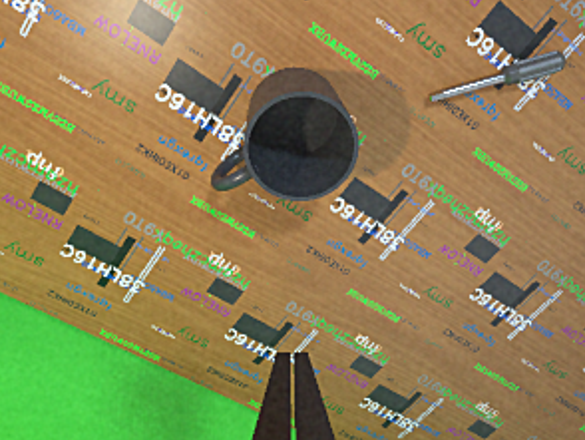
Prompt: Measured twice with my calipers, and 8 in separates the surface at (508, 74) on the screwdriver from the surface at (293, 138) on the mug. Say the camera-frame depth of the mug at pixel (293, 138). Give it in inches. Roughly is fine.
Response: About 18 in

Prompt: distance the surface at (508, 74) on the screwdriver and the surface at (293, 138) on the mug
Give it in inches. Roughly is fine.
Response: 8 in

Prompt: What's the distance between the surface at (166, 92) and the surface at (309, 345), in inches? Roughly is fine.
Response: About 13 in

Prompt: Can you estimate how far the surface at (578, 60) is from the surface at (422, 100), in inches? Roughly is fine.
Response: About 6 in

